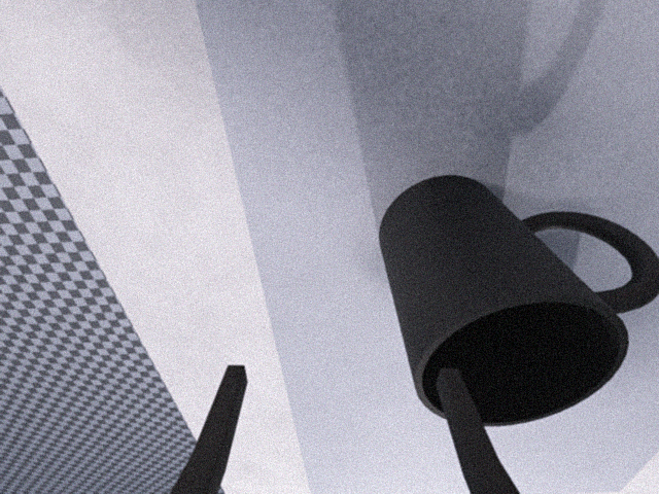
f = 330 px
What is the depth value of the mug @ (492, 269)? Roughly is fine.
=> Around 12 cm.
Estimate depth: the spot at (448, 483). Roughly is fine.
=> Around 42 cm.
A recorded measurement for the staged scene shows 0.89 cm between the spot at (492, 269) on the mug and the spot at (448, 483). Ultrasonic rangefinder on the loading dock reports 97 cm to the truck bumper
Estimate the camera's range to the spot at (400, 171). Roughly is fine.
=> Around 20 cm.
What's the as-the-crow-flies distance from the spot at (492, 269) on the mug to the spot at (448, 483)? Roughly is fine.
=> I think there's been a mix-up: it looks like 43 cm, not 0.89 cm.
